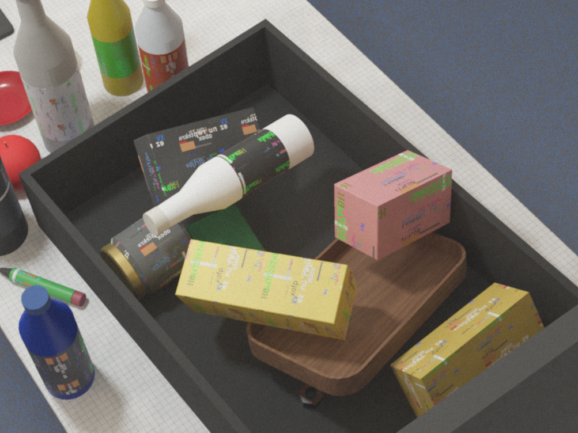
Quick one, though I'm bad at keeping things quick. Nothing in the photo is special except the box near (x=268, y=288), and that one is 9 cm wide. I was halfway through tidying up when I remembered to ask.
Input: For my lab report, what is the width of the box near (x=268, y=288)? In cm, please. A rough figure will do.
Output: That's given as 9 cm.
